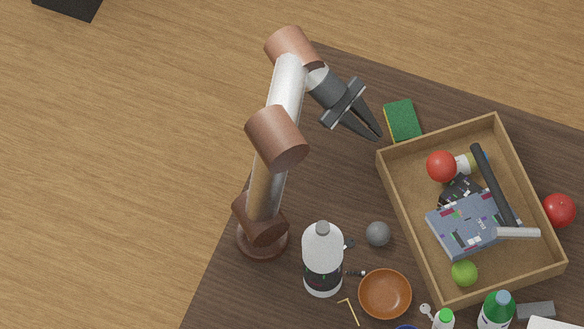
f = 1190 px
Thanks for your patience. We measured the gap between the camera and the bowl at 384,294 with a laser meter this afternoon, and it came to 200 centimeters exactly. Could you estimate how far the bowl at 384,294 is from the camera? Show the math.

Depth = 200.0 cm (as stated)
So the depth is 200.0 cm.
